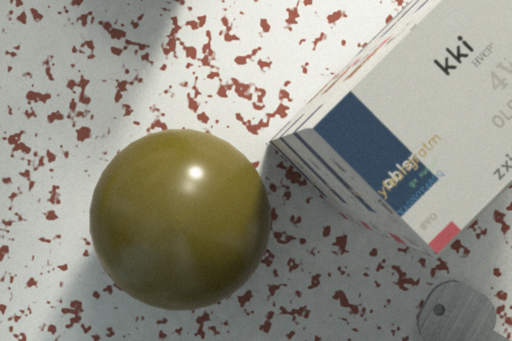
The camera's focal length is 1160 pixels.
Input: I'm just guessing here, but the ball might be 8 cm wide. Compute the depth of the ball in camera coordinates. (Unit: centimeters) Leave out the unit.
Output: 33.1
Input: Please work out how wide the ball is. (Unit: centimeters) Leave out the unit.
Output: 5.5
